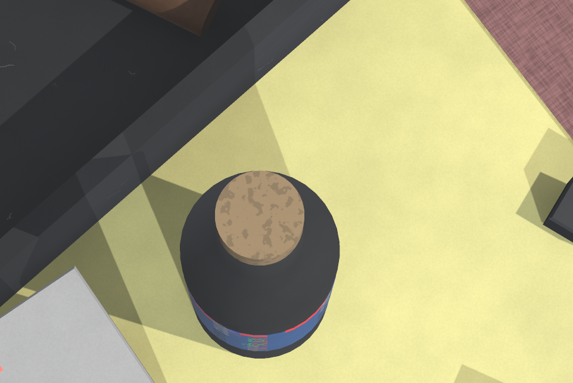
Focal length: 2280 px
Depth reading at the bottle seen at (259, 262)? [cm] 76.9 cm
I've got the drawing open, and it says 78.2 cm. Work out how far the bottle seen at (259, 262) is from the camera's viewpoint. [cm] 78.2 cm
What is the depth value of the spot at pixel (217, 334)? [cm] 94.7 cm
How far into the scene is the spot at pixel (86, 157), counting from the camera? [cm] 101.2 cm
